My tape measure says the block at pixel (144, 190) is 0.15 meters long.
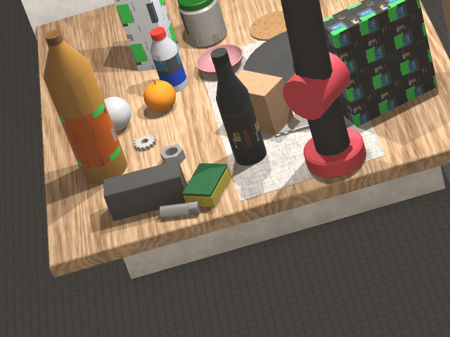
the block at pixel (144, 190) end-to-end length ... 0.15 meters
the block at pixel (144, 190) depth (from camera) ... 2.73 meters
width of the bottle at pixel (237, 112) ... 0.06 meters
